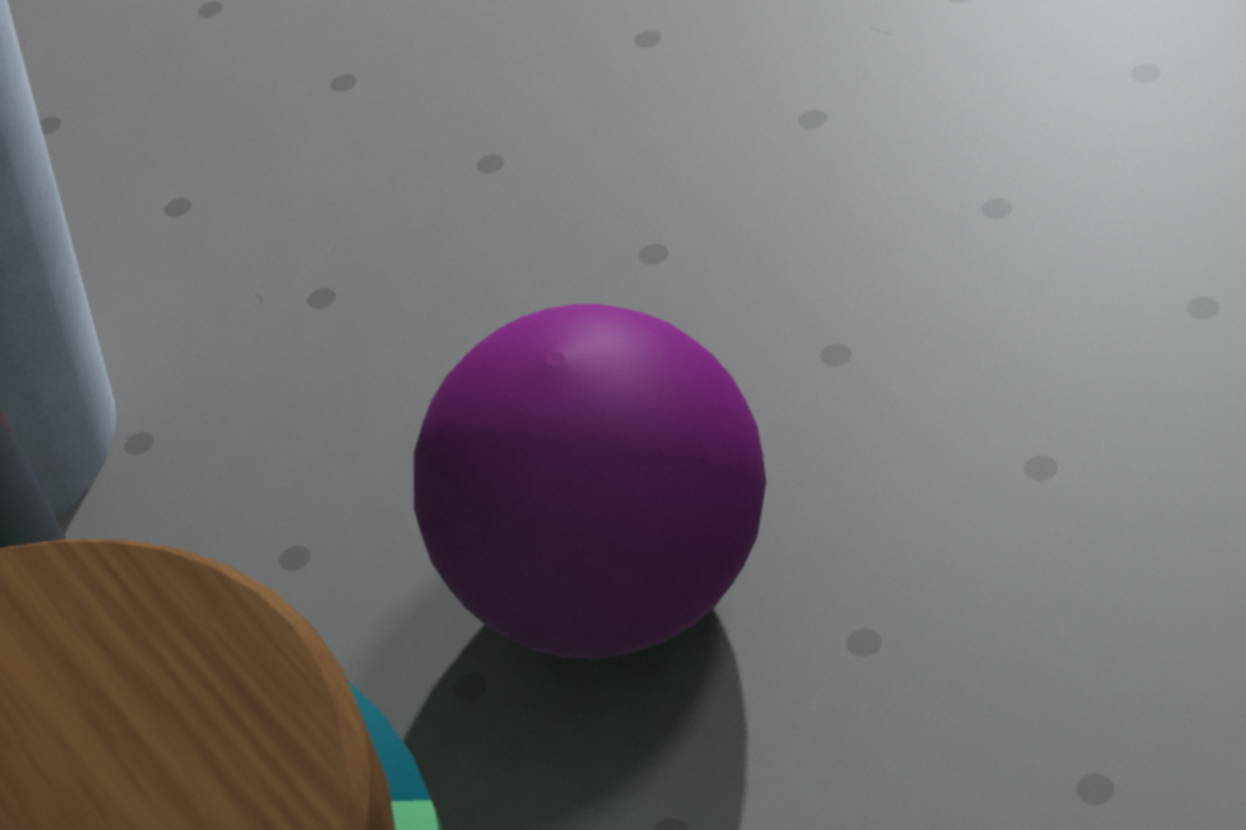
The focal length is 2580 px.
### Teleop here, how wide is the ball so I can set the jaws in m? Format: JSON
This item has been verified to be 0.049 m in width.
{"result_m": 0.049}

